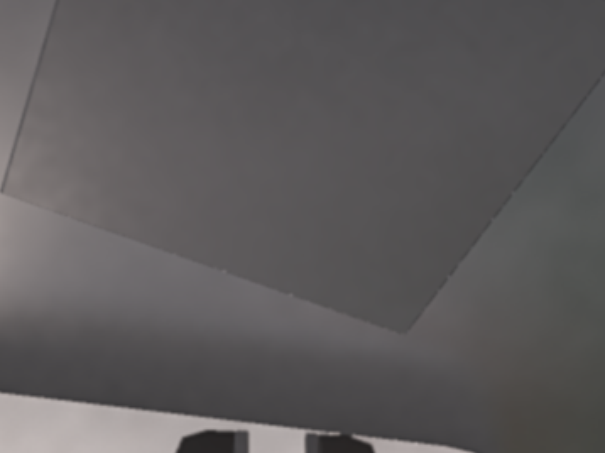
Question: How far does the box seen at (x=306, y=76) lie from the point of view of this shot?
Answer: about 15.9 centimetres

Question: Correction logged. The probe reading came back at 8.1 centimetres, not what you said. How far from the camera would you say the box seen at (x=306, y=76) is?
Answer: 8.1 centimetres

